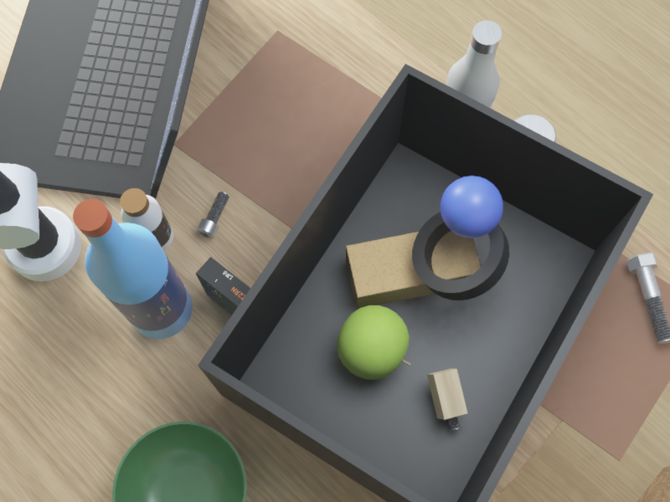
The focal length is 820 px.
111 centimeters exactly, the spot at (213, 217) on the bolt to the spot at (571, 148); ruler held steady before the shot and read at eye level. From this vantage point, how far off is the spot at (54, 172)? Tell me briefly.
The depth of the spot at (54, 172) is 104.6 centimeters.
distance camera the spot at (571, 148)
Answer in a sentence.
The distance from the camera to the spot at (571, 148) is 186.7 centimeters.
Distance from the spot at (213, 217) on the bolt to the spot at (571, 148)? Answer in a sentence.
The spot at (213, 217) on the bolt and the spot at (571, 148) are 111 centimeters apart.
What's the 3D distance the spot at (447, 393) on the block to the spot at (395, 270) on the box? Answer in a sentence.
In the real scene, the spot at (447, 393) on the block and the spot at (395, 270) on the box are separated by 15.2 centimeters, point to point.
